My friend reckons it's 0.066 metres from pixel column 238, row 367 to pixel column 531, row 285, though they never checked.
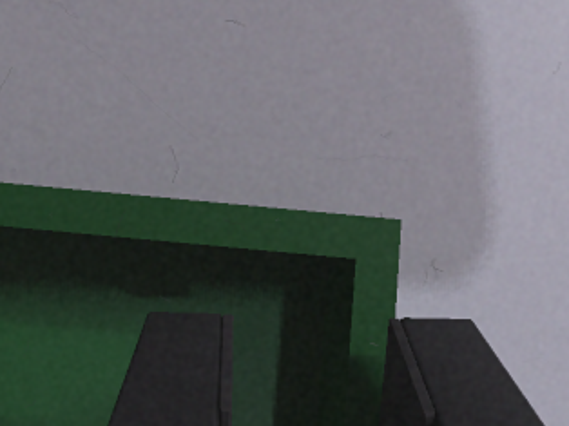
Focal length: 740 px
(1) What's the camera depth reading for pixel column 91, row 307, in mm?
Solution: around 128 millimeters
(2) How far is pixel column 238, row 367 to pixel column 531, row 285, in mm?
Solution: around 54 millimeters
